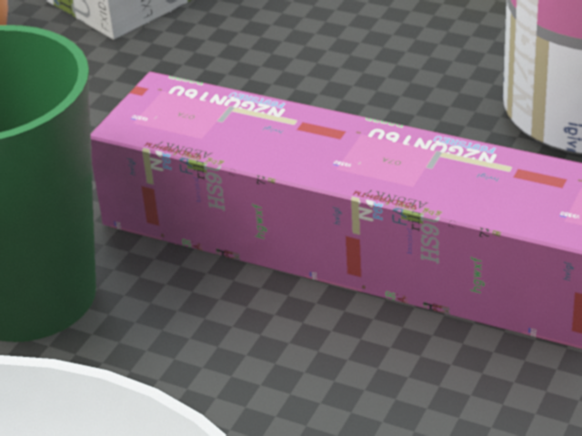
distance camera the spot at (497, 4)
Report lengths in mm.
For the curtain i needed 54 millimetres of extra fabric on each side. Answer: 651 millimetres
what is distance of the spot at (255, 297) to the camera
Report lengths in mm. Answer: 508 millimetres
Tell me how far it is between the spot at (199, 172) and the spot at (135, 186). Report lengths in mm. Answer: 30 millimetres
